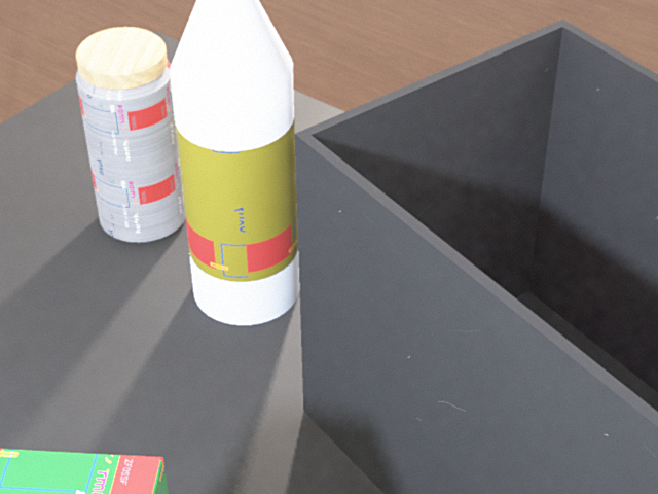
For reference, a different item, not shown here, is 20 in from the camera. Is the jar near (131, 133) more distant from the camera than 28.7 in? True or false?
True
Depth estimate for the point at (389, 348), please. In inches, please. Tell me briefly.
Close to 26.4 in.
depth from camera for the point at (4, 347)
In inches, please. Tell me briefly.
Depth: 33.6 in.
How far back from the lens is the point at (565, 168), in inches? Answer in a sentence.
The camera is 31.3 in from the point at (565, 168).
